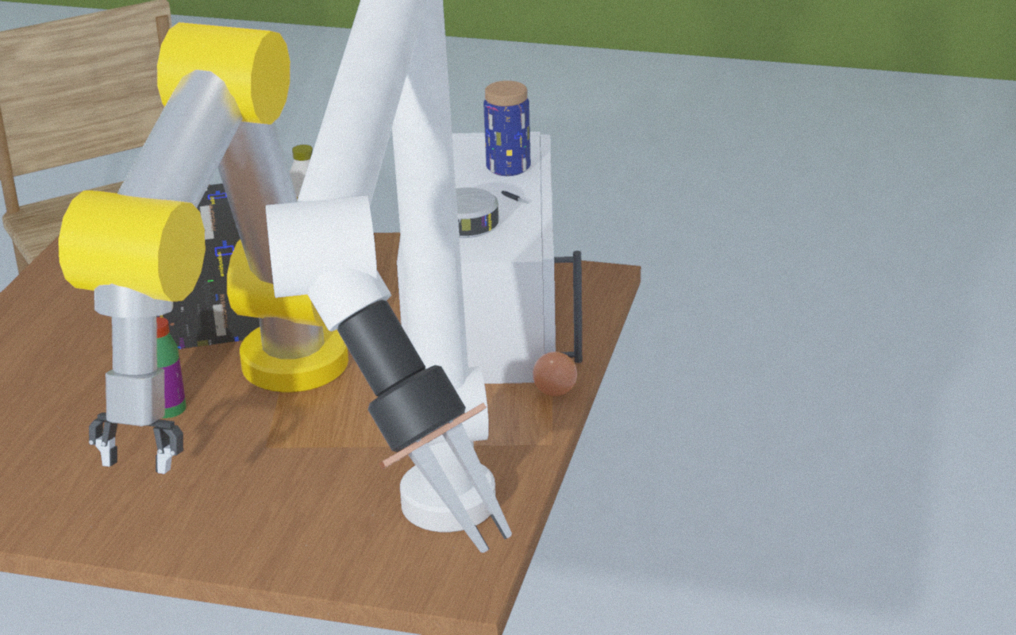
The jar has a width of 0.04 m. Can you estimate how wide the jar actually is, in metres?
0.04 m
